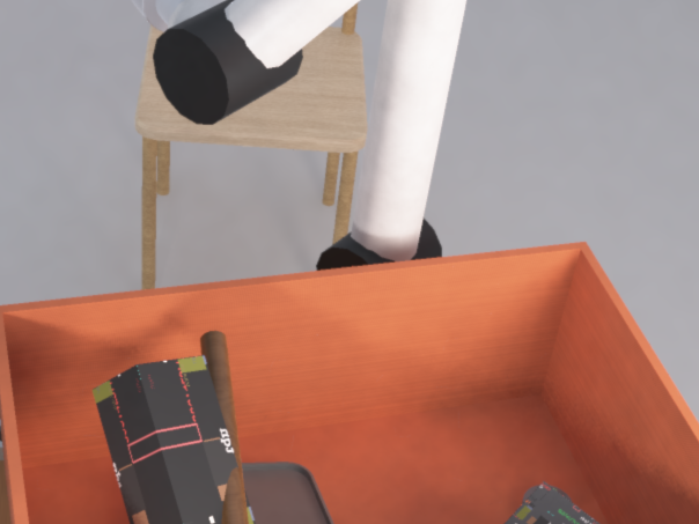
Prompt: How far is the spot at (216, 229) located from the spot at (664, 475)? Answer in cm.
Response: 187.2 cm

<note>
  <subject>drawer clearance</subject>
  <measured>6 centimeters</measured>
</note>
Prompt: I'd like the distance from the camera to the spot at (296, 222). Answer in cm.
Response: 307.8 cm

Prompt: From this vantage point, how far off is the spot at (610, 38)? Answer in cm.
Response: 385.2 cm

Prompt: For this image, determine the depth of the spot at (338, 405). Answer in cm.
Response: 145.6 cm

